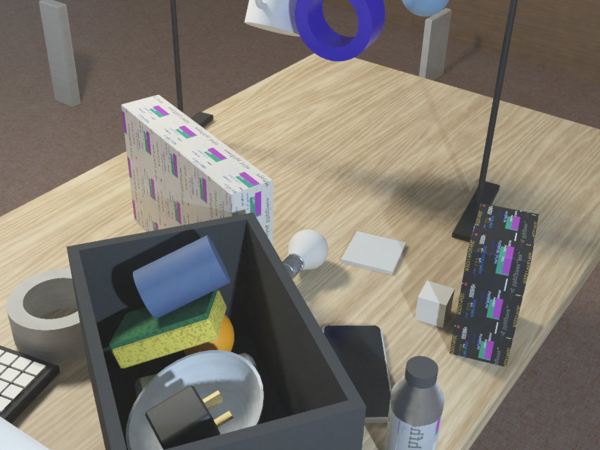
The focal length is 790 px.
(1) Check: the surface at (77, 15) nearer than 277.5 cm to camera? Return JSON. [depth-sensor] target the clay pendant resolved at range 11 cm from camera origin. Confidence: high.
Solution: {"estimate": false}
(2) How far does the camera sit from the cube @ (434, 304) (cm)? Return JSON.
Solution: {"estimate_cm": 96.2}
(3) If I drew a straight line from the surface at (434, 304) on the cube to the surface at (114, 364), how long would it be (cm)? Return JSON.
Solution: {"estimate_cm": 38.4}
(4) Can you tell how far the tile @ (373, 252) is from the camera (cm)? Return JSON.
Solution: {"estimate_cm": 109.2}
